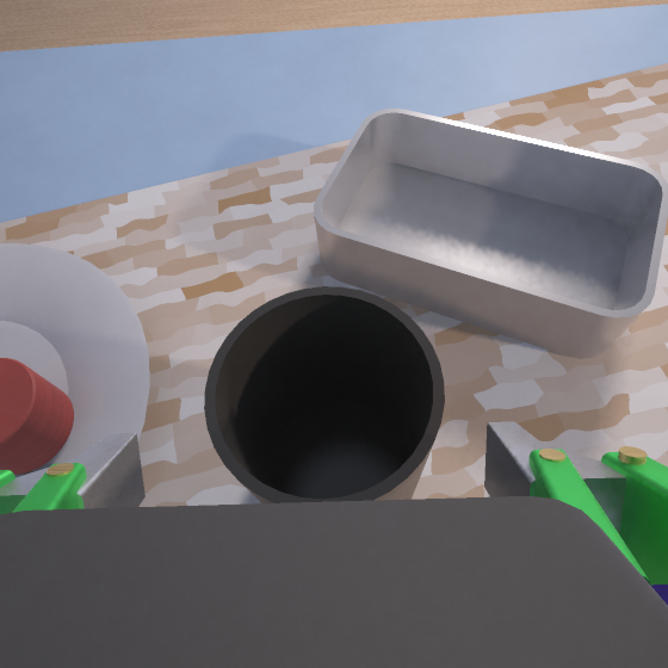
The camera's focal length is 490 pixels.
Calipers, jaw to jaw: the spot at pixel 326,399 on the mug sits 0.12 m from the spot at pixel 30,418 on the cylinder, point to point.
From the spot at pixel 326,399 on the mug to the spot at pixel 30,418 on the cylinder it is 0.12 m.
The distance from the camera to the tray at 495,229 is 0.267 m.
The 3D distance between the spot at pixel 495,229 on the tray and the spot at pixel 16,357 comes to 0.257 m.
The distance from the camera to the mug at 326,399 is 0.221 m.
